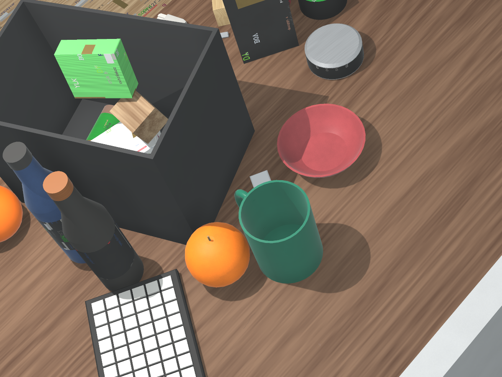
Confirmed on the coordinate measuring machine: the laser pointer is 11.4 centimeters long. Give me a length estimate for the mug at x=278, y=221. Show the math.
Distance from the camera ≈ 108.5 cm
Endpoints: (265, 182), (295, 282)
Apparent size = sqrt((295 - 265)^2 + (282 - 182)^2) = 104 px
Focal length ≈ 860 px
Actual size = distance from the camera * apparent size / focal length = 108.5 * 104 / 860 = 13.1 cm
